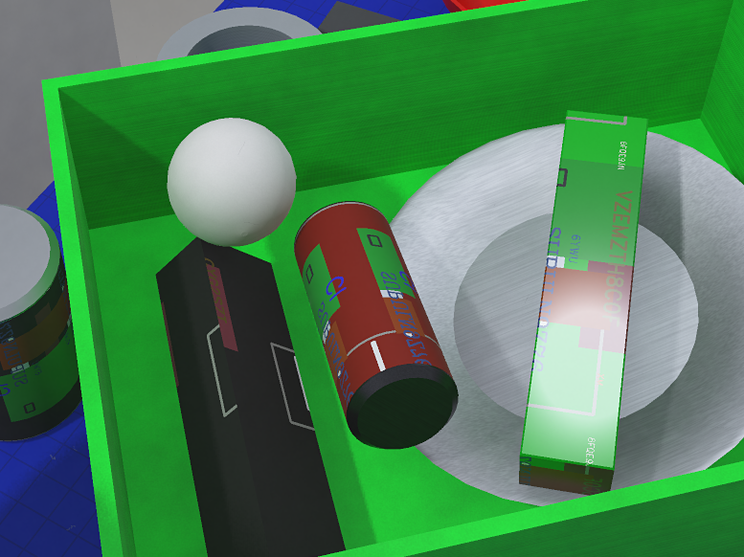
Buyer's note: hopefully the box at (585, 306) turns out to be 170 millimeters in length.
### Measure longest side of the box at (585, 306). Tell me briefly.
My estimate is 194 millimeters.

